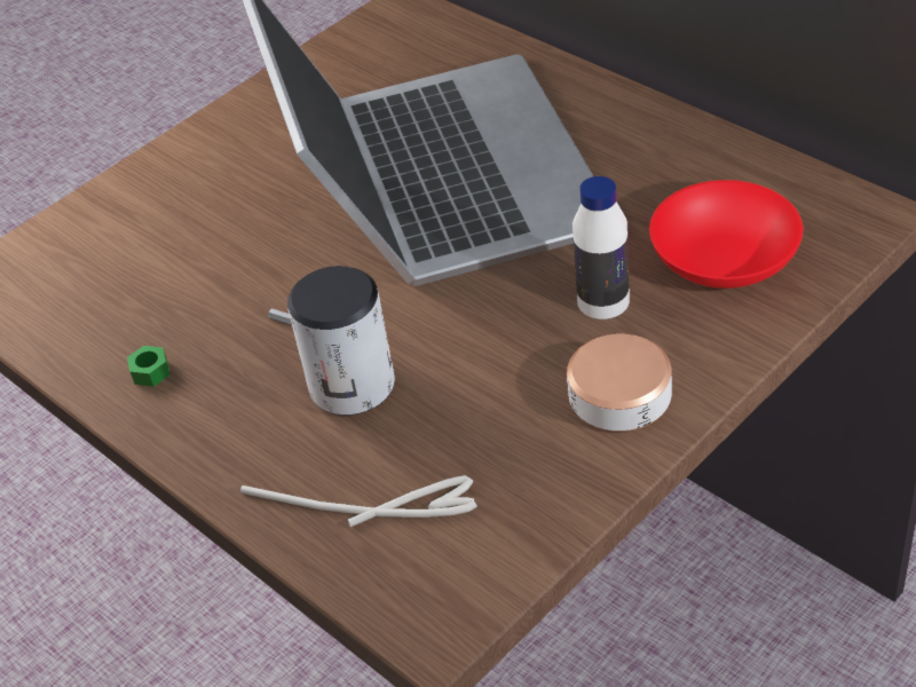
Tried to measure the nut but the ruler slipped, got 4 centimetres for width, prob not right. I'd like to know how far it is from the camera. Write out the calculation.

Actual size ≈ 3.1 cm
Opposite edges: (131, 372), (166, 360)
Apparent size = √((166 − 131)² + (372 − 360)²) = 37 px
Focal length ≈ 1490 px
Depth = focal length × actual size / apparent size = 1490 × 3.1 / 37 = 124.8 cm
